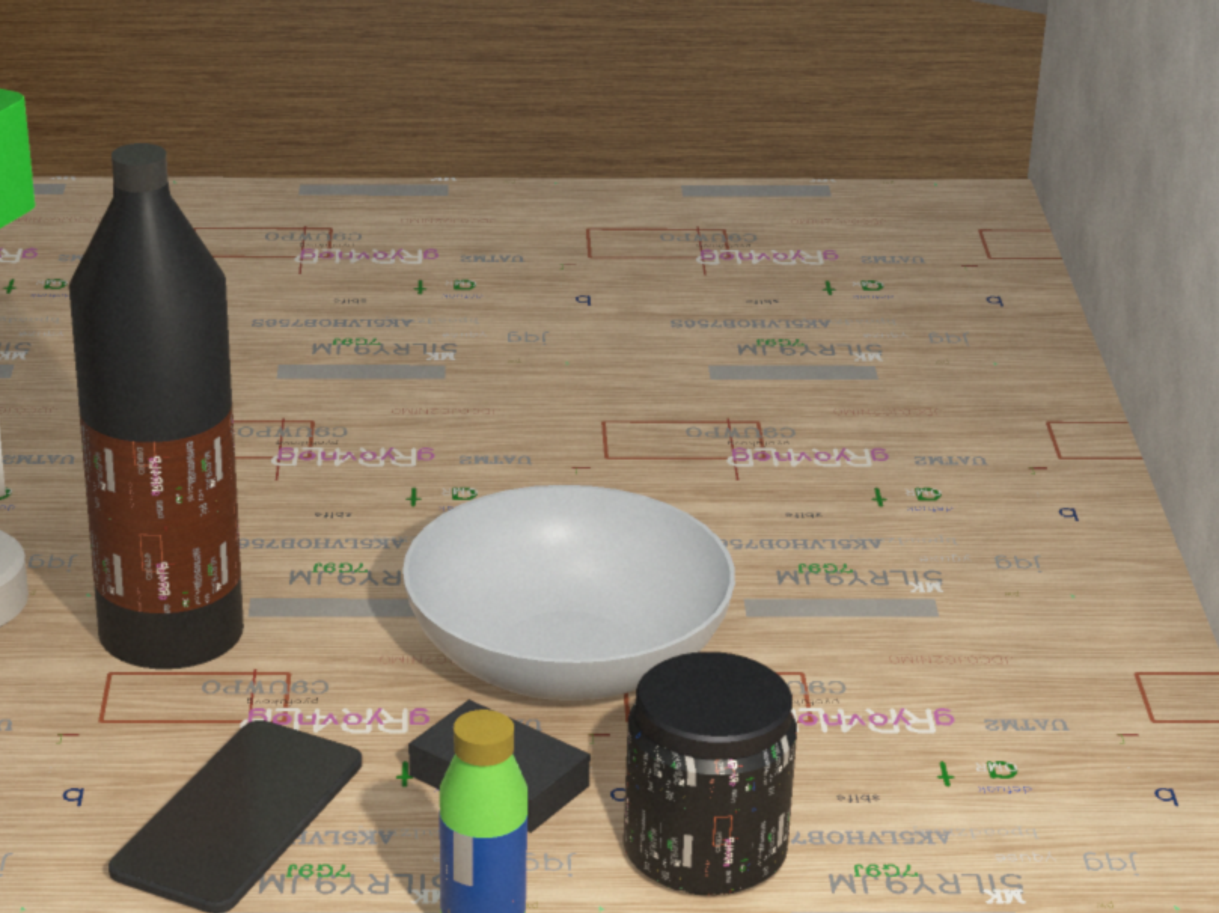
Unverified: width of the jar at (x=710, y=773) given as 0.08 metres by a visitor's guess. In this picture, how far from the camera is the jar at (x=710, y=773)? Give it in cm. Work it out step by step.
Actual size ≈ 8.7 cm
Edge pixels: (626, 766), (792, 779)
Size in the image = √((792 − 626)² + (779 − 766)²) = 167 px
Focal length ≈ 2810 px
Depth = focal length × actual size ÷ size in the image = 2810 × 8.7 ÷ 167 = 146.4 cm
